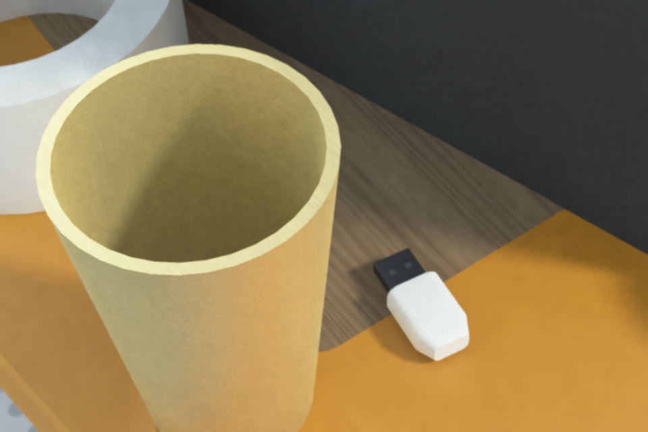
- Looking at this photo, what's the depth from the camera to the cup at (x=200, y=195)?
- approx. 31.9 cm
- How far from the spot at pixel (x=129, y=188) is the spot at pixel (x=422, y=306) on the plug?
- approx. 9.4 cm
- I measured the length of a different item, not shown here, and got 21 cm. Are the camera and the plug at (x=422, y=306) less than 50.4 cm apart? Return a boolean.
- true
